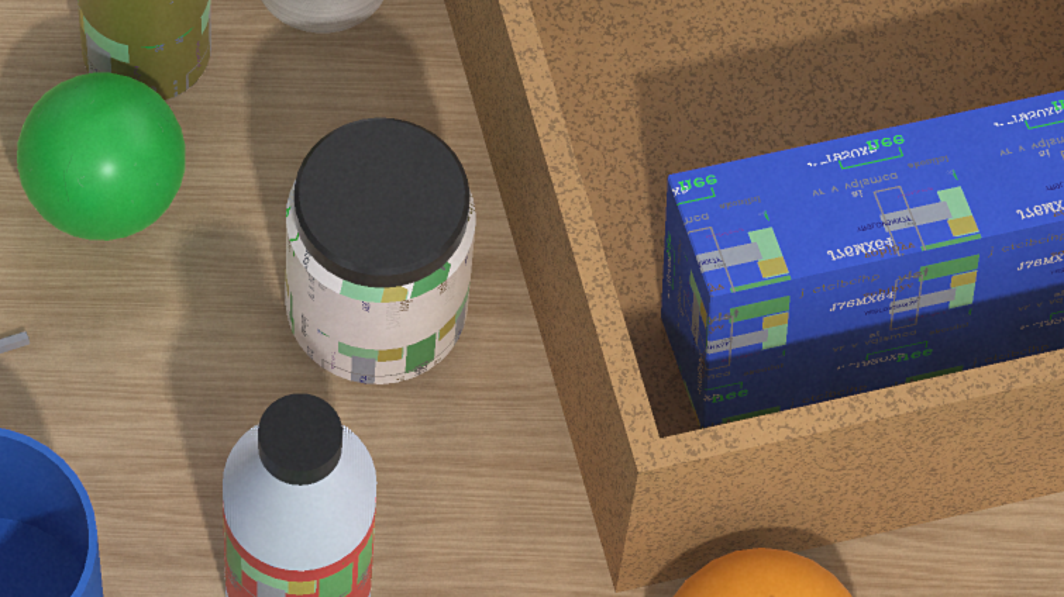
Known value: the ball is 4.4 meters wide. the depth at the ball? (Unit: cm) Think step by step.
4.4 meters can't be right, so I'll go by the picture.
True span ~ 6.6 cm
Opposite edges: (17, 156), (185, 156)
Apparent span = 185 - 17 = 168 px
Focal length ~ 4390 px
Depth = focal length * true span / apparent span = 4390 * 6.6 / 168 = 172.5 cm
